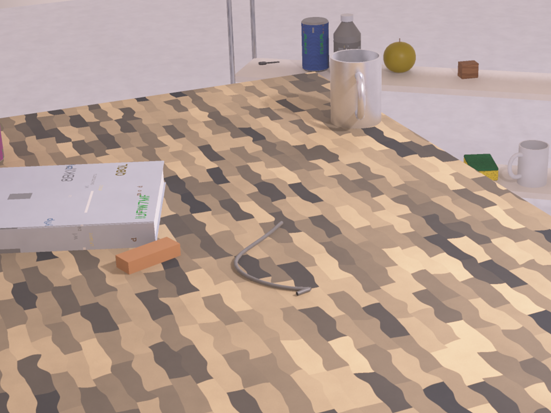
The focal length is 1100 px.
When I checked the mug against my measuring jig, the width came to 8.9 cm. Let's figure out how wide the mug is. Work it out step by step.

Actual size ≈ 8.9 cm (from the question)
So the width is 8.9 cm.
